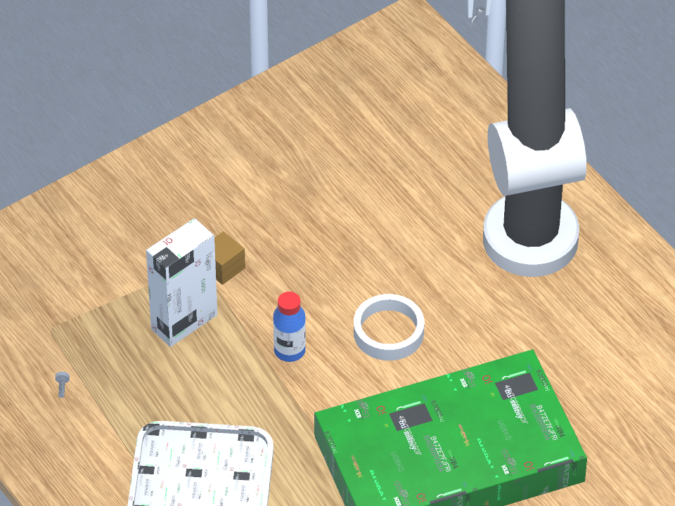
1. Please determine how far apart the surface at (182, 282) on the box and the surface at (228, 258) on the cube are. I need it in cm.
14 cm or so.
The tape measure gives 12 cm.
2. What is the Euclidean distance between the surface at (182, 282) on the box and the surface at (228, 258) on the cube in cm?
12 cm
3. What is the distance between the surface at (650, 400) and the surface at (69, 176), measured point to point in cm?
It comes to 75 cm.
